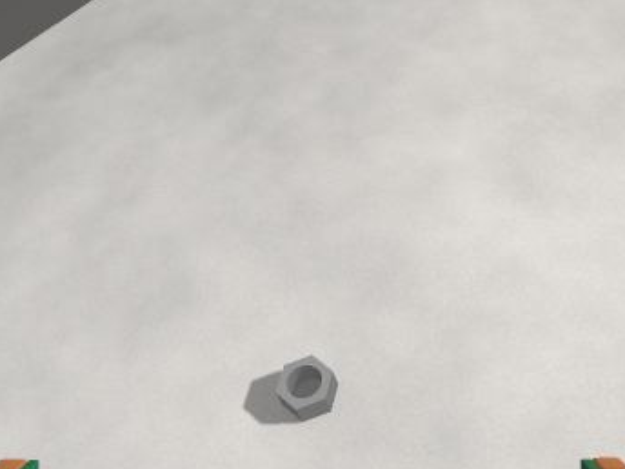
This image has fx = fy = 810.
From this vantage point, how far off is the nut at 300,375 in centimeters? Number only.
20.5
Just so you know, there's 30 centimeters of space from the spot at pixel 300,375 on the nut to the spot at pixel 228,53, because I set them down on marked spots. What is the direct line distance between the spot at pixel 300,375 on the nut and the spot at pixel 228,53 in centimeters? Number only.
30
